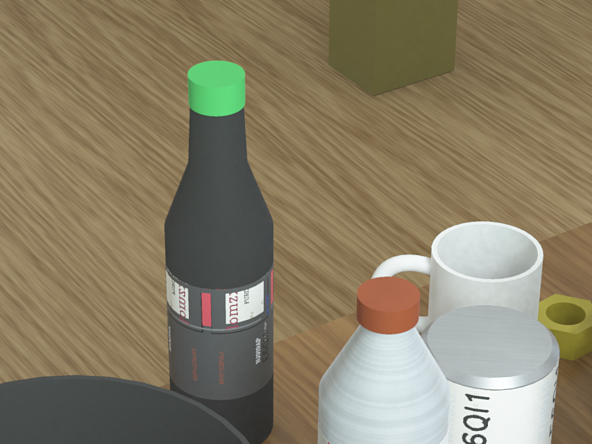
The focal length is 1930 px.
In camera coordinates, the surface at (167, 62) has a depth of 2833mm.
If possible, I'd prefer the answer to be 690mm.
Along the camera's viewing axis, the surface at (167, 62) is 2833mm out.
